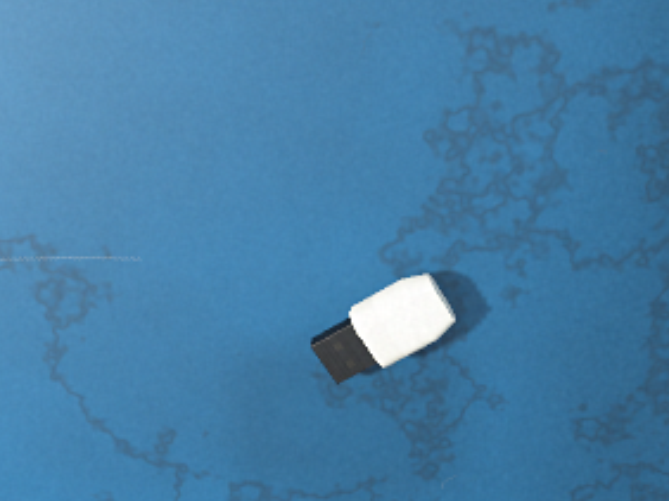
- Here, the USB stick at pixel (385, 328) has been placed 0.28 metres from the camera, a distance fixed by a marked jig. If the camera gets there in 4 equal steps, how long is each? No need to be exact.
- 0.07 metres
